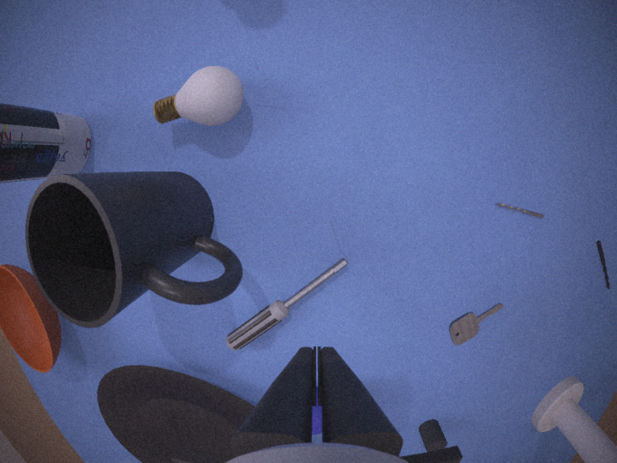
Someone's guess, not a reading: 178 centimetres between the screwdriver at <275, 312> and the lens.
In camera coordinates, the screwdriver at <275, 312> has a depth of 19 centimetres.
